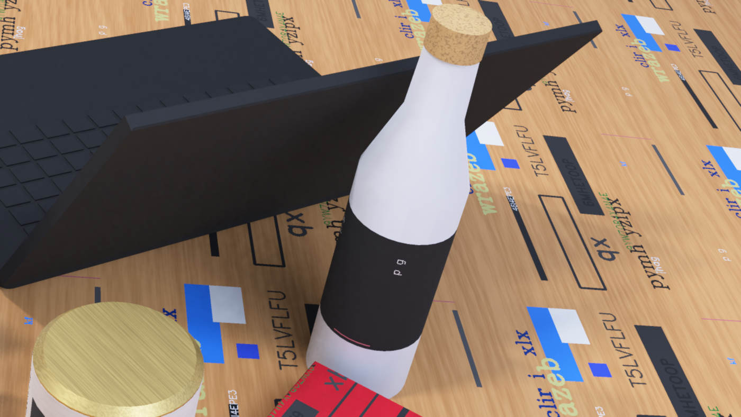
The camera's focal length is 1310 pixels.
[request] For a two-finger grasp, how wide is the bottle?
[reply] 59 millimetres
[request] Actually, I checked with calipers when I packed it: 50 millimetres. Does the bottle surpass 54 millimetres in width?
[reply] no
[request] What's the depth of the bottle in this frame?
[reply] 565 millimetres
